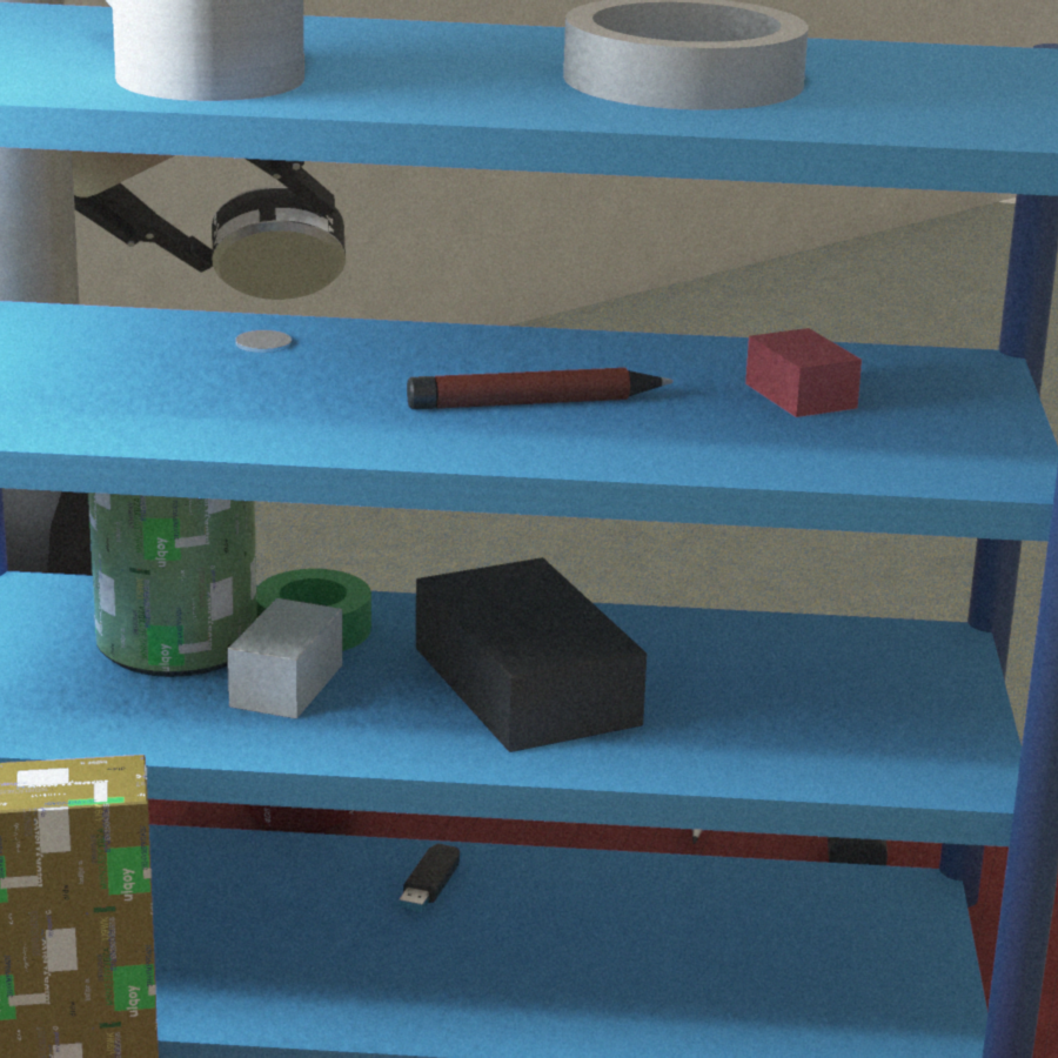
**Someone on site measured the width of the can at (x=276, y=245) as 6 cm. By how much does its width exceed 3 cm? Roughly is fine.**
3 cm

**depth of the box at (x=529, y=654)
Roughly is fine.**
74 cm

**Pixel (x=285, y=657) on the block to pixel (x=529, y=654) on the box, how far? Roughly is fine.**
8 cm

